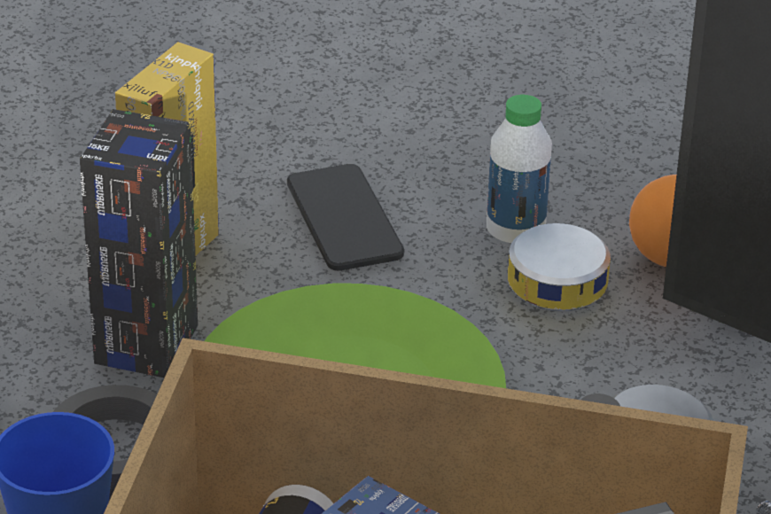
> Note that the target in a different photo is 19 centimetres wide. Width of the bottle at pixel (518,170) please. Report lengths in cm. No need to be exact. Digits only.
5
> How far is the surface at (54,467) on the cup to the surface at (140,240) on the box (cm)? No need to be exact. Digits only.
20
